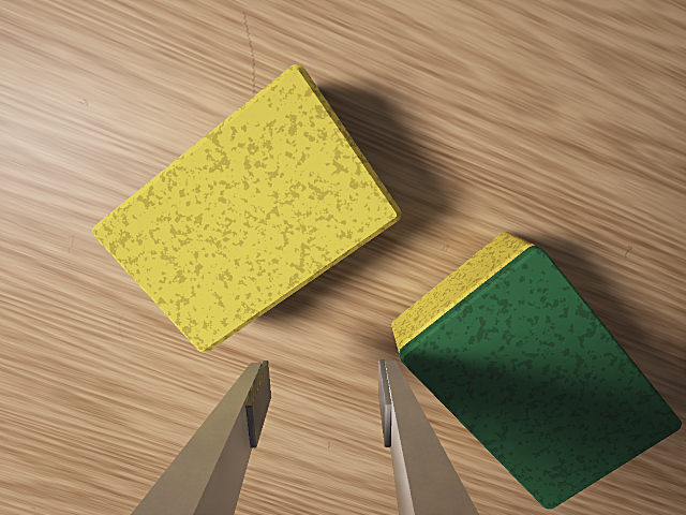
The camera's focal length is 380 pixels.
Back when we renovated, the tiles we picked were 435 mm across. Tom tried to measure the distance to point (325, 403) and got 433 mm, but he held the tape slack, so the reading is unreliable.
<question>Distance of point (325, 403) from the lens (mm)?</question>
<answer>192 mm</answer>
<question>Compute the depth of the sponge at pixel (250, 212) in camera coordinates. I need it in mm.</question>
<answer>131 mm</answer>
